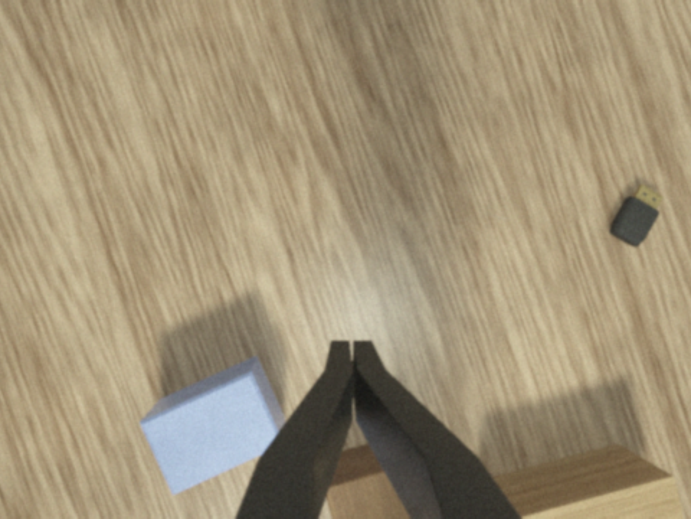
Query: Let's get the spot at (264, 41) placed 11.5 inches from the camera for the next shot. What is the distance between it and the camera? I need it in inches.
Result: It's 12.9 inches away.
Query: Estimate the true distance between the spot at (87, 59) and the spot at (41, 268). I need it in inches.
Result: I'd say 4.5 inches.
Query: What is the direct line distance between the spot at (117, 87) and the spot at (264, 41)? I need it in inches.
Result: About 3.3 inches apart.
